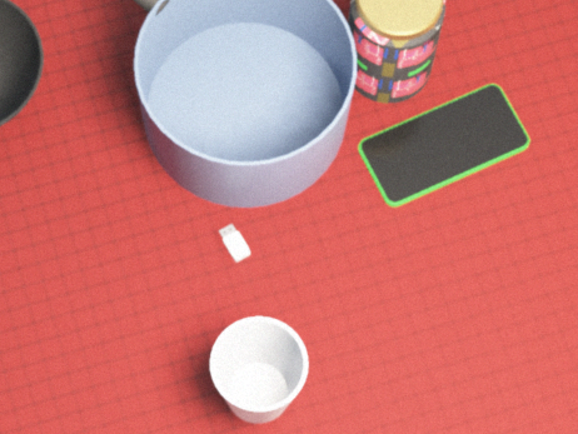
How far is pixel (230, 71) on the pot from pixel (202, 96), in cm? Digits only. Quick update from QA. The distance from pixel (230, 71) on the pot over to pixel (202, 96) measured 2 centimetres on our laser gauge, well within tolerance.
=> 2
